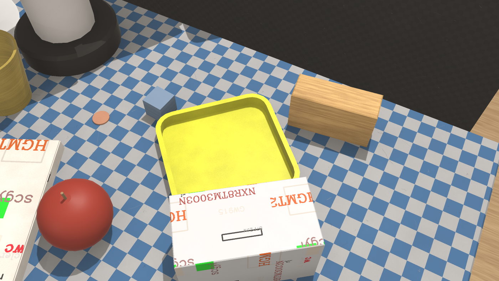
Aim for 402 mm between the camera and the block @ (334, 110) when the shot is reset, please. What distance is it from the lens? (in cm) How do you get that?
Physical size ≈ 6.2 cm
Endpoints: (326, 135), (340, 84)
Apparent size = √((340 − 326)² + (135 − 84)²) = 53 px
Focal length ≈ 460 px
Distance from the camera = focal length × physical size / apparent size = 460 × 6.2 / 53 = 53.8 cm
